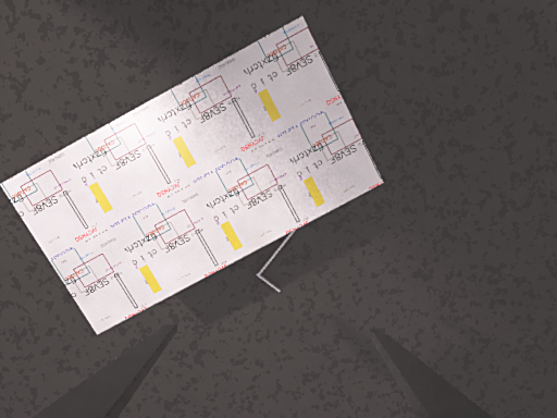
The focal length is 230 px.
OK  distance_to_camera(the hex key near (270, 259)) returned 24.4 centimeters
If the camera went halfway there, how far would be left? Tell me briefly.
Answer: It works out to 12.2 centimeters.
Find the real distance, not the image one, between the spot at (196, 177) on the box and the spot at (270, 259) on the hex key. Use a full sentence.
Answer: The 3D distance between the spot at (196, 177) on the box and the spot at (270, 259) on the hex key comes to 12.8 centimeters.
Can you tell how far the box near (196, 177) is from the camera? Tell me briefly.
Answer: The box near (196, 177) sits 14.8 centimeters from the camera.
